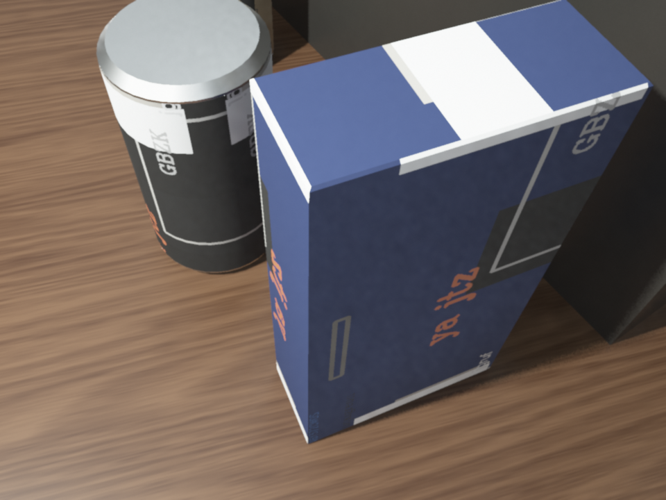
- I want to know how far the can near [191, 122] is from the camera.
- 234mm
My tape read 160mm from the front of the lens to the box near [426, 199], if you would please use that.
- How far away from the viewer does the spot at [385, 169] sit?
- 142mm
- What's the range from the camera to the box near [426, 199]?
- 160mm
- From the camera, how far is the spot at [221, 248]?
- 311mm
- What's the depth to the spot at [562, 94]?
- 157mm
